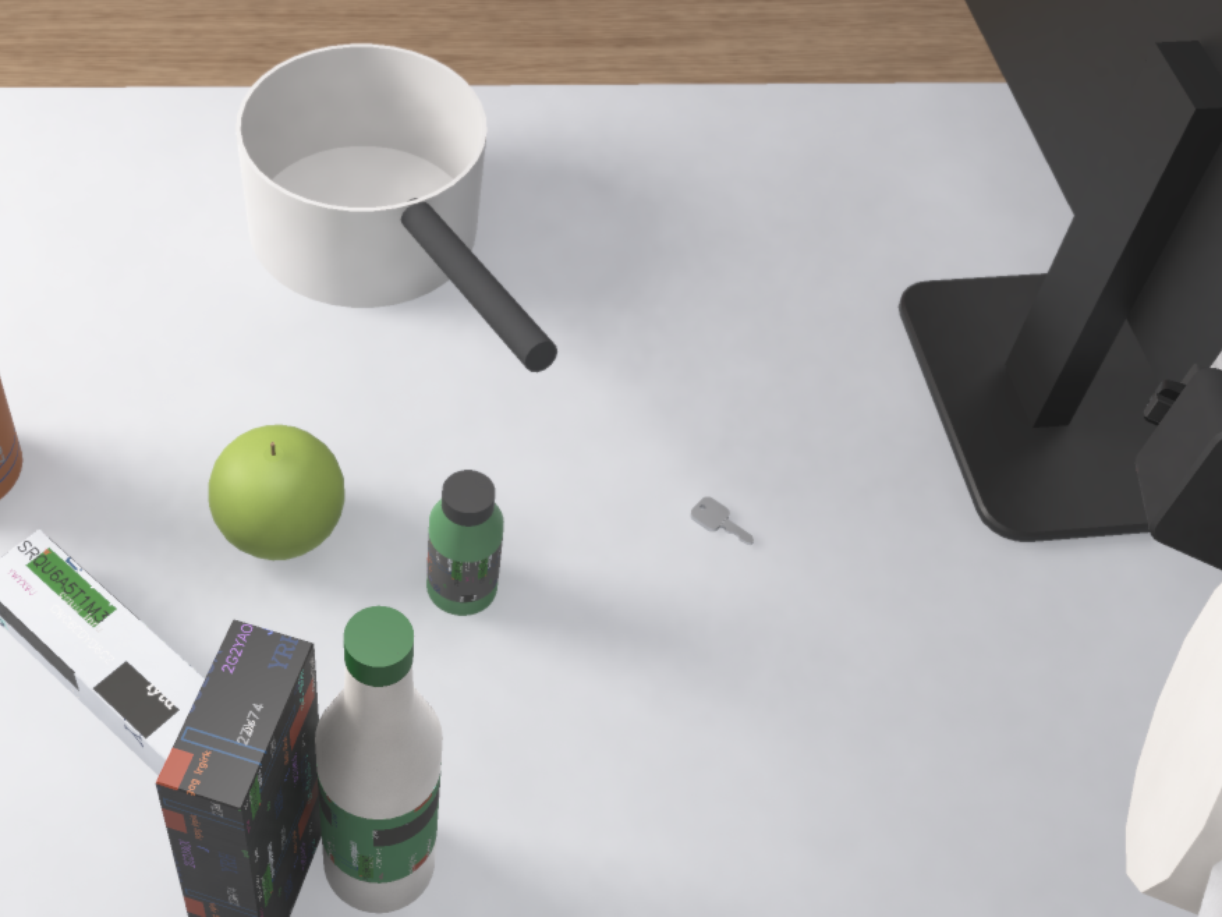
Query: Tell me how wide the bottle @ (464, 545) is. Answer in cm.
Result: roughly 4.2 centimeters
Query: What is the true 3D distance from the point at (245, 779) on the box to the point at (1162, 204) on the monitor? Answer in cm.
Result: roughly 59.6 centimeters
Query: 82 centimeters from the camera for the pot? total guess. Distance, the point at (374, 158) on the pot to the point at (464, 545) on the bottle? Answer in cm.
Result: roughly 40.4 centimeters
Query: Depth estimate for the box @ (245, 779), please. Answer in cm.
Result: roughly 67.5 centimeters
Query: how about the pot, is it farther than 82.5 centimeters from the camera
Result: yes
